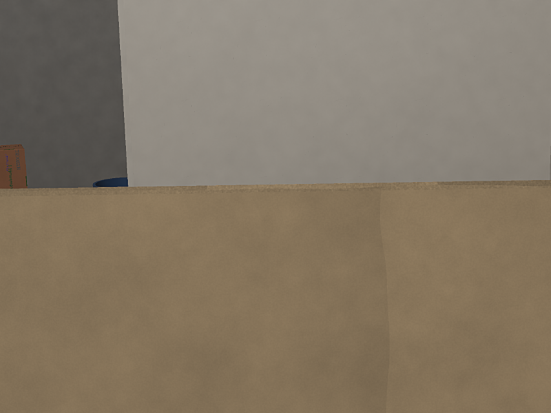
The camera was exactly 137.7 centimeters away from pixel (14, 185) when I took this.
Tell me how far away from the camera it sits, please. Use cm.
137.7 centimeters.
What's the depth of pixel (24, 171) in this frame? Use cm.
137.8 centimeters.
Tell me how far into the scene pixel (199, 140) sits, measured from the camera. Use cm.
118.2 centimeters.
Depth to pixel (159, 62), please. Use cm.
117 centimeters.
